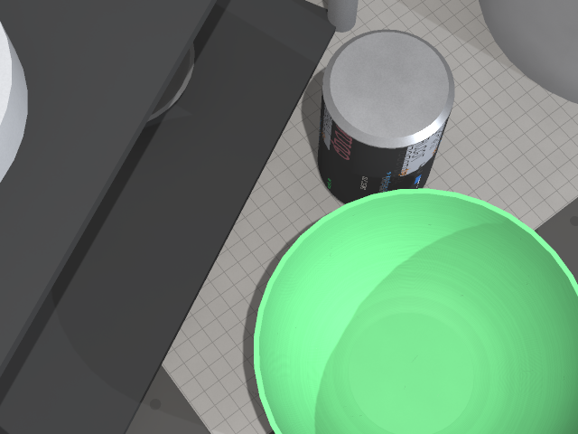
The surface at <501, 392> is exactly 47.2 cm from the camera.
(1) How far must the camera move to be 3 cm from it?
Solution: 44.2 cm
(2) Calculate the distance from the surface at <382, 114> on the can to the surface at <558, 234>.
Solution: 13.3 cm
